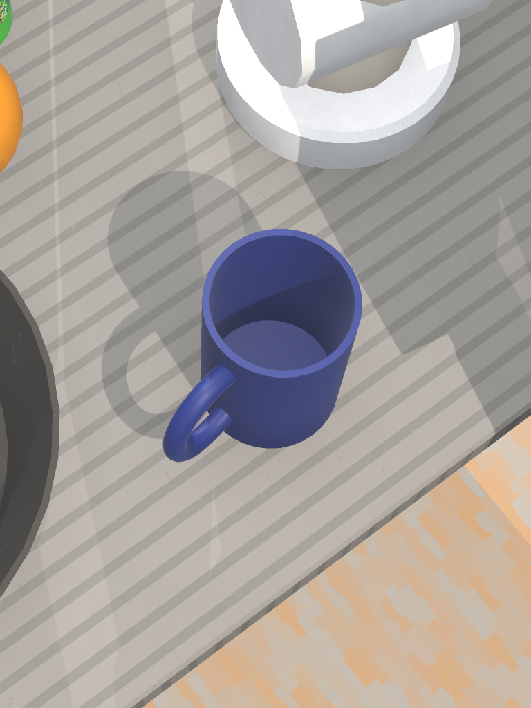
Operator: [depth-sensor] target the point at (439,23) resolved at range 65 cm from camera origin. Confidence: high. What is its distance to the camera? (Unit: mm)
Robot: 650 mm
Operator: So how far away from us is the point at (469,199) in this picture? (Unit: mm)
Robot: About 719 mm
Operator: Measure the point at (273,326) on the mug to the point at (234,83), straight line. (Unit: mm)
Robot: About 119 mm
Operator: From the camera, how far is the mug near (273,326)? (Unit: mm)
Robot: About 687 mm
